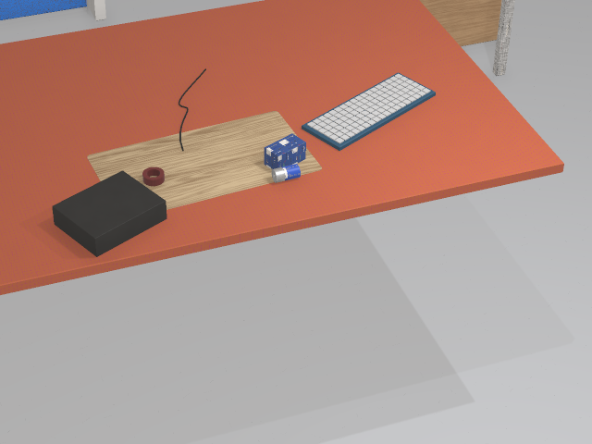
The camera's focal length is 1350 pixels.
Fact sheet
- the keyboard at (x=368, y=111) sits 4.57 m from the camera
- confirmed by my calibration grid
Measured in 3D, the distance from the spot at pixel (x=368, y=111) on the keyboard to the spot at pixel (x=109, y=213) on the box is 1.03 m.
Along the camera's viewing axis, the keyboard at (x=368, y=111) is 4.57 m out.
